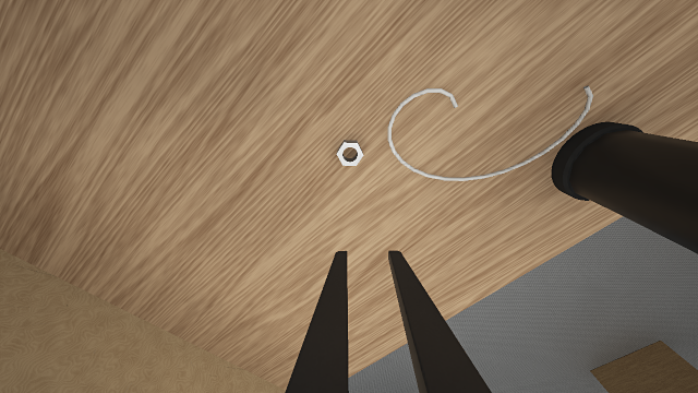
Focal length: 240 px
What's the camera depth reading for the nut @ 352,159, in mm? approximately 273 mm
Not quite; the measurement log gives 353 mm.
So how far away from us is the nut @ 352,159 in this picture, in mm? 353 mm
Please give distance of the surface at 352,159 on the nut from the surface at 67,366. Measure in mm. approximately 560 mm
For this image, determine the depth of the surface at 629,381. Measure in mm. approximately 2014 mm
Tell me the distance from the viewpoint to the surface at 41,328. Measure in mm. approximately 393 mm
